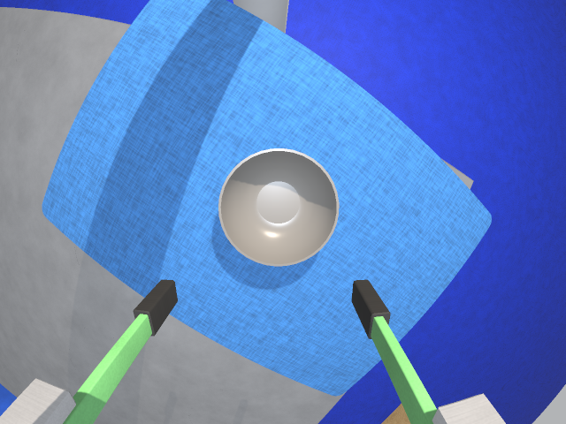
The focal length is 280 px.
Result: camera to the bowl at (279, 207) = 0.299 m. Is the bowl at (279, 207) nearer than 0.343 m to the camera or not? yes
